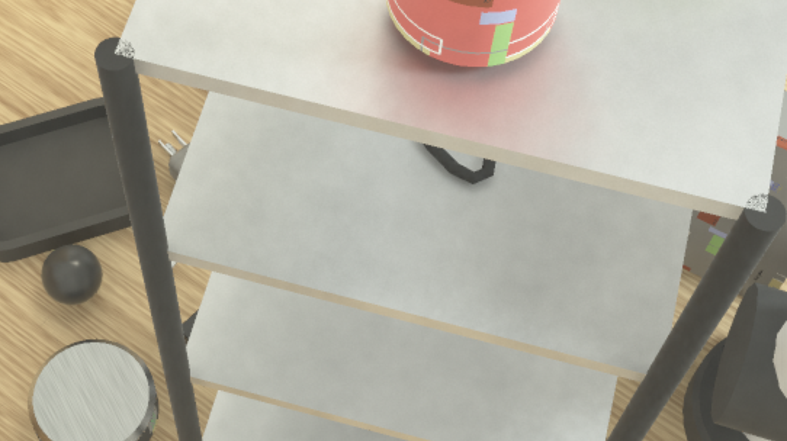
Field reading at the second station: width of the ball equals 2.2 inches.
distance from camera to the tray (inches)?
59.4 inches.

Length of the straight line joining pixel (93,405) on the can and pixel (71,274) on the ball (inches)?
5.1 inches.

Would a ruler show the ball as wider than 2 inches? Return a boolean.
True

